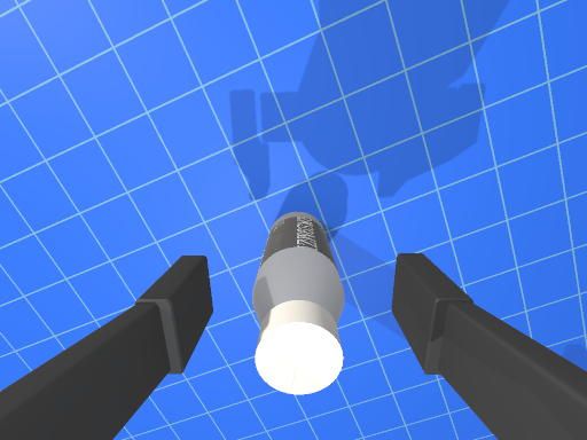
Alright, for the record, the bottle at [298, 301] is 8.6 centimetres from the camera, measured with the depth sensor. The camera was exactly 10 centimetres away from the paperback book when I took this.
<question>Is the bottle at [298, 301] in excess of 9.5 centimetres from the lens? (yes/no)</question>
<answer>no</answer>
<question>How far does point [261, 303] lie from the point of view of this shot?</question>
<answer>In camera coordinates, point [261, 303] has a depth of 9.8 centimetres.</answer>
